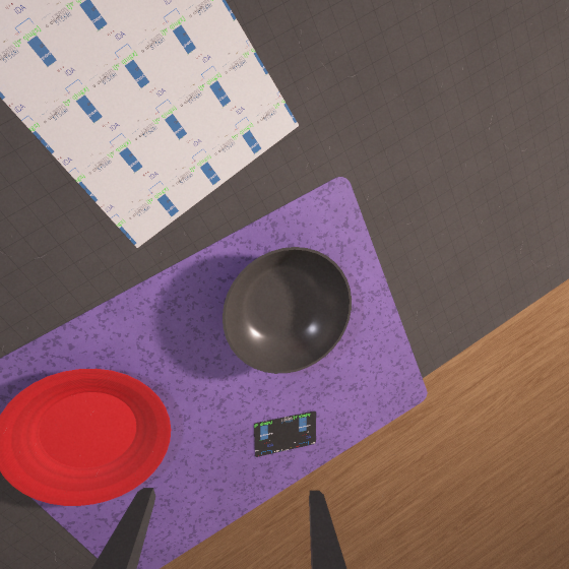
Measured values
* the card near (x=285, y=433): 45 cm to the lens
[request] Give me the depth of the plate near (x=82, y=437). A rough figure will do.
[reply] Around 38 cm
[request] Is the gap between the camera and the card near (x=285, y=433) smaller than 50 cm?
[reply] Yes
